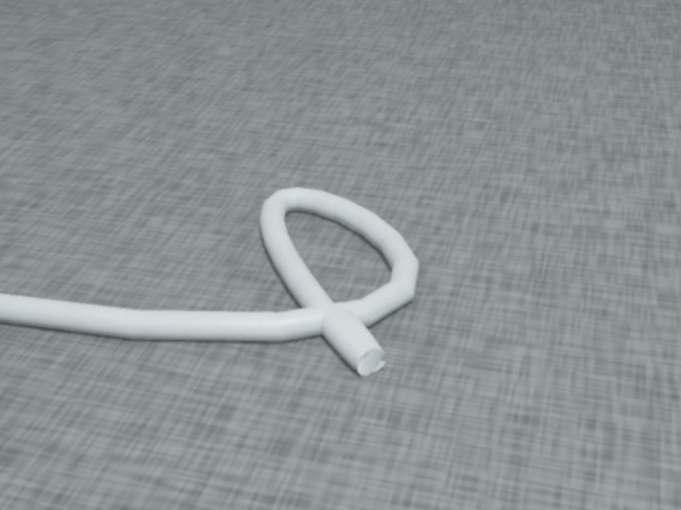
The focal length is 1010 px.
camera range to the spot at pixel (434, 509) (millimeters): 188
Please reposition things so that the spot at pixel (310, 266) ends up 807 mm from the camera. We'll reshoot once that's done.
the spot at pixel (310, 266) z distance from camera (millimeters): 263
